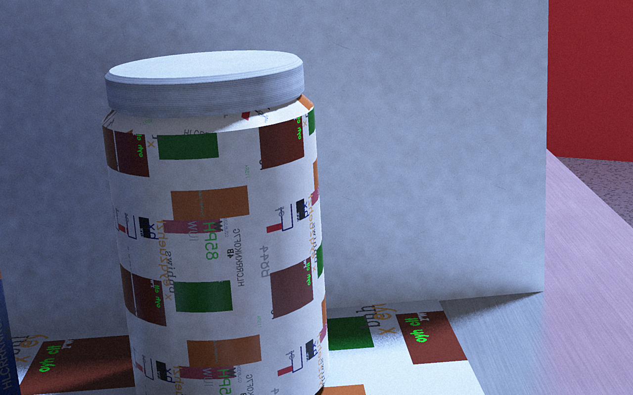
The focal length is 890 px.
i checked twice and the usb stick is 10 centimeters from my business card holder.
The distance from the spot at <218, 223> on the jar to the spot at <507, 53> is 19 centimeters.
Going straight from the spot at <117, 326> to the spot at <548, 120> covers 303 centimeters.
